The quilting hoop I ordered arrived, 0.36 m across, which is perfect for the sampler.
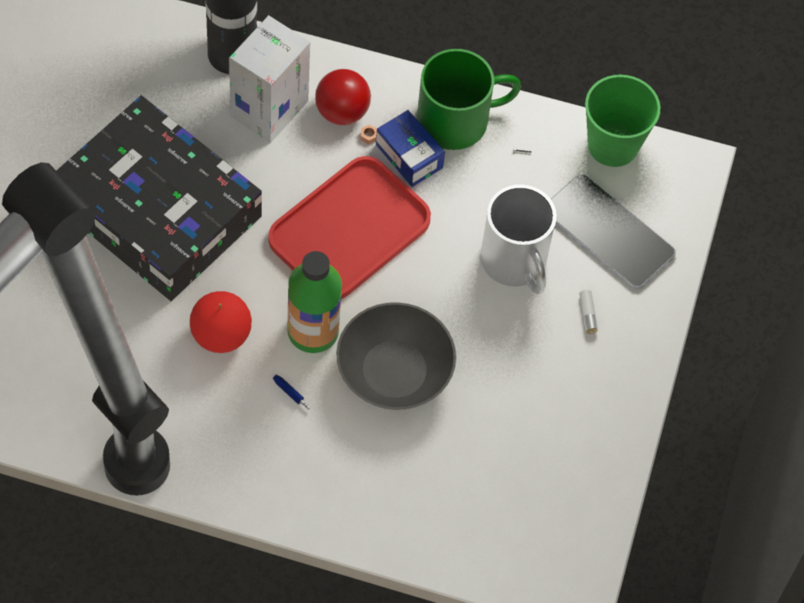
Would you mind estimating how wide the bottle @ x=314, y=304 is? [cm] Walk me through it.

Distance from the camera ≈ 259.8 cm
Edge pixels: (288, 301), (340, 302)
Size in pixels = sqrt((340 - 288)^2 + (302 - 301)^2) = 52 px
Focal length ≈ 2370 px
Physical size = distance from the camera * size in pixels / focal length = 259.8 * 52 / 2370 = 5.7 cm
